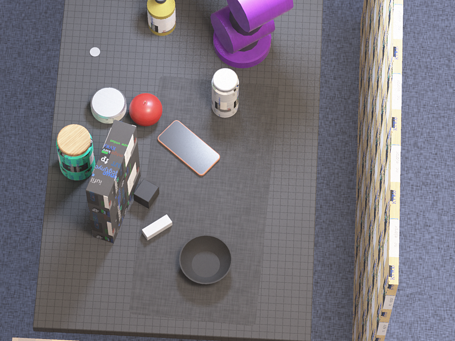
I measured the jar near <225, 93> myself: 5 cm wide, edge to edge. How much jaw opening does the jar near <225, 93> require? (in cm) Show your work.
Actual size ≈ 5.0 cm (from the question)
Answer: 5.0 cm
